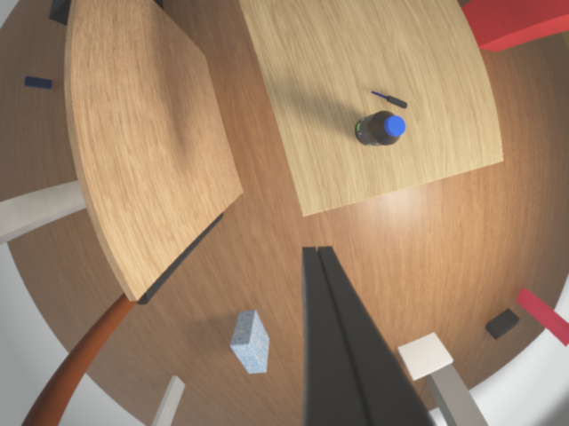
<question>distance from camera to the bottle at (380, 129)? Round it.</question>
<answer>Roughly 30 cm.</answer>
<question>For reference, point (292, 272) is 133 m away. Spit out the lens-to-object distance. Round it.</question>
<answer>133 m can't be right. It looks like about 133 cm.</answer>
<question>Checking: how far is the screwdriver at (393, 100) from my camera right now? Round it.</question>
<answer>The screwdriver at (393, 100) sits about 36 cm away.</answer>
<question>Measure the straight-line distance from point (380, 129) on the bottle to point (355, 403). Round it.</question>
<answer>approx 34 cm</answer>
